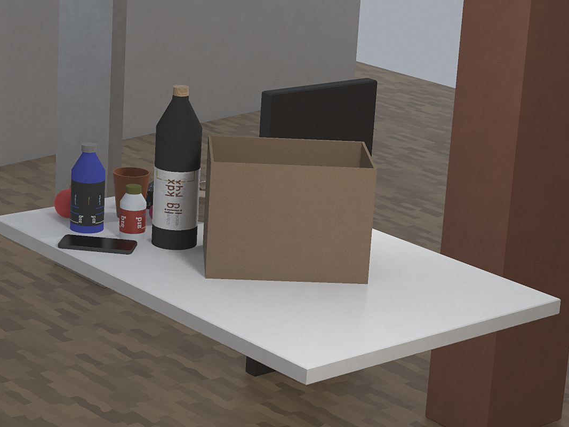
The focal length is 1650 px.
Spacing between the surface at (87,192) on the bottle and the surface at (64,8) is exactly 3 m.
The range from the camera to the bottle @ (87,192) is 4.32 m.
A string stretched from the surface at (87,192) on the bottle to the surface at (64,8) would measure 3 m.
